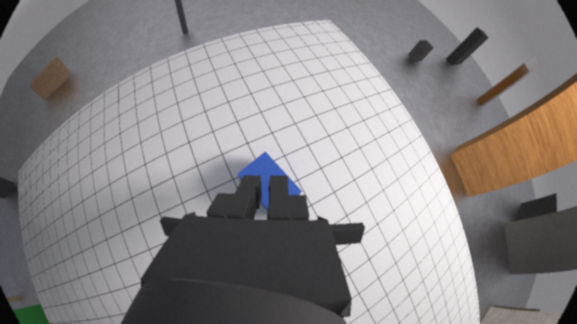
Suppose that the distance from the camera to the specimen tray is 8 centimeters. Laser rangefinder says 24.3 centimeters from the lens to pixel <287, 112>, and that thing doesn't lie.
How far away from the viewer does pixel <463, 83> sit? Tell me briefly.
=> Depth: 158.3 centimeters.
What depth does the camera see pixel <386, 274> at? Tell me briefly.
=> Depth: 19.9 centimeters.
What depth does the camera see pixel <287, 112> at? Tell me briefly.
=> The stated value is 24.3 centimeters.
